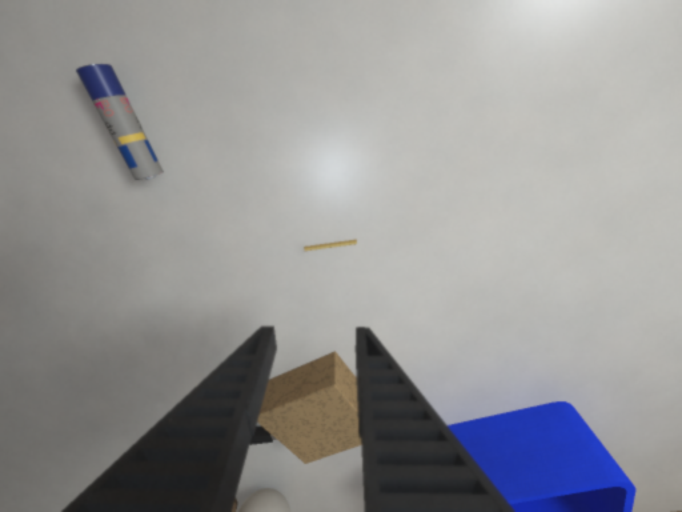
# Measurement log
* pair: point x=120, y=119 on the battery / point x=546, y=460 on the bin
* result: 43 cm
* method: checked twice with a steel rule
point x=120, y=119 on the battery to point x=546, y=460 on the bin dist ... 43 cm
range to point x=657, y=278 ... 24 cm
